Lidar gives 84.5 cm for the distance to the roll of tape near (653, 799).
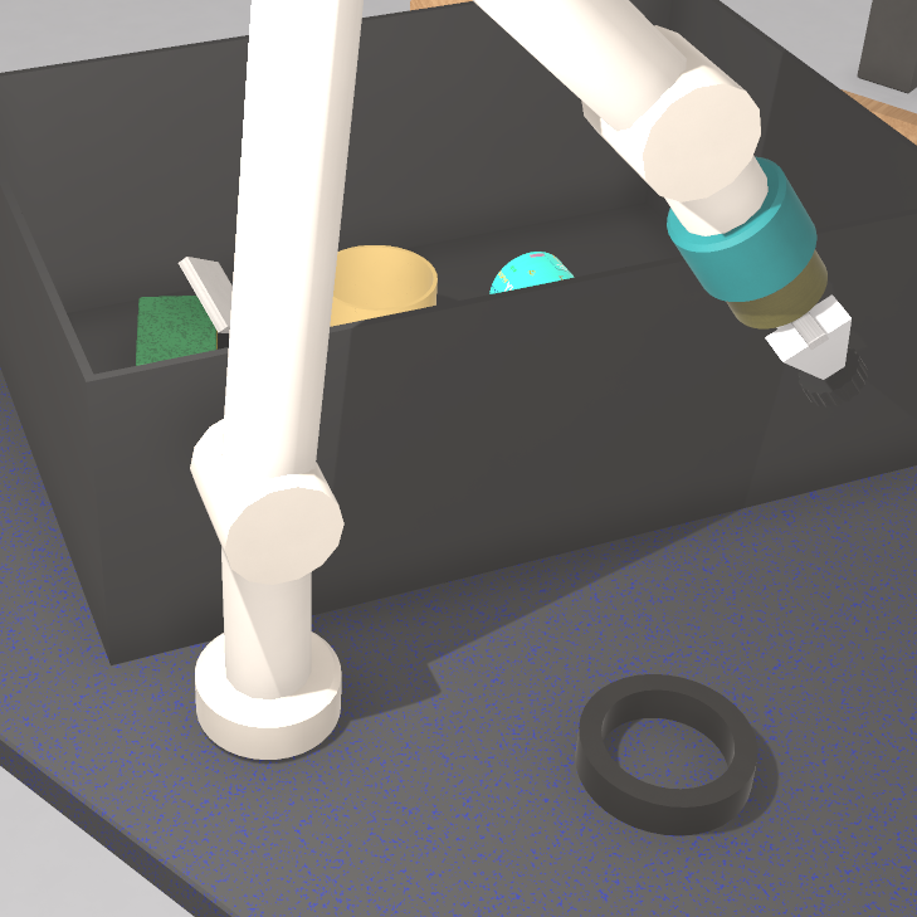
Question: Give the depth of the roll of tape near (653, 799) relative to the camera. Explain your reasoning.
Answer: Distance ≈ 84.5 cm (given)
There's nothing to calculate: the depth is 84.5 cm.
